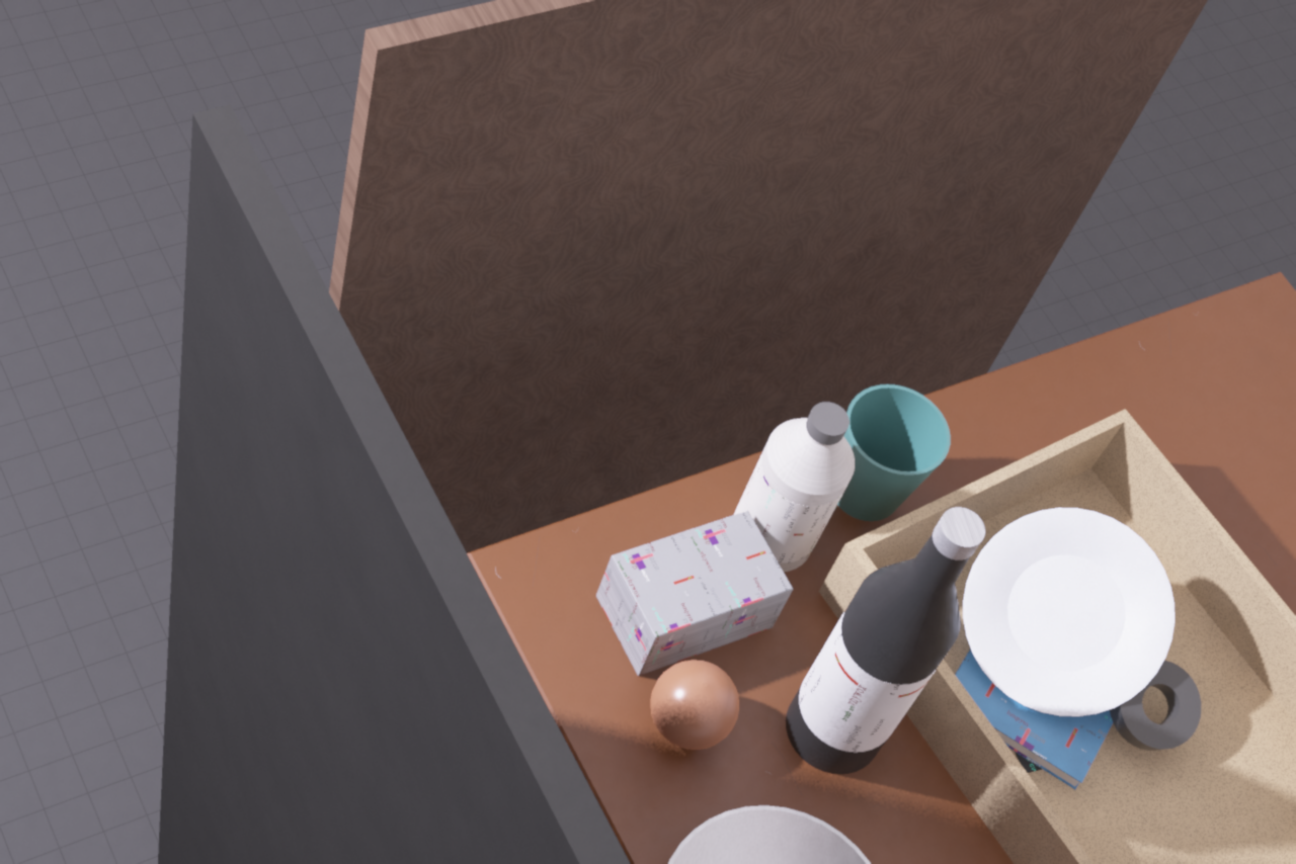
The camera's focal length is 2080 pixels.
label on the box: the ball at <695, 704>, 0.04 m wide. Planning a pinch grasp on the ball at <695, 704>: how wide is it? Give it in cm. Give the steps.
Physical span ≈ 4.0 cm, as given
There's nothing to calculate: the width is 4.0 cm.
